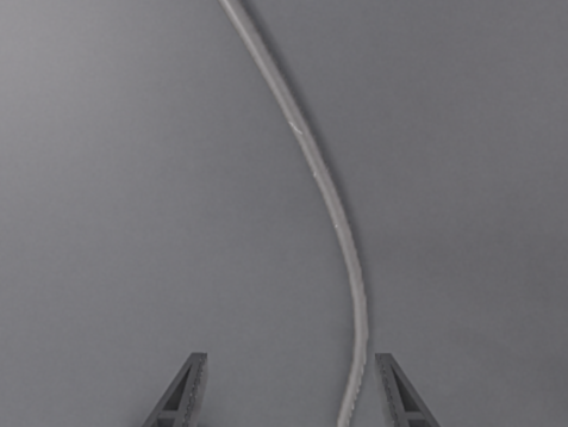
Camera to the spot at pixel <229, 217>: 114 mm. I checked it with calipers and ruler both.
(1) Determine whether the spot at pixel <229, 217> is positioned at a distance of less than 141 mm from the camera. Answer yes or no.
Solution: Yes.
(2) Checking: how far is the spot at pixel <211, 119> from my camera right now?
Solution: 102 mm.
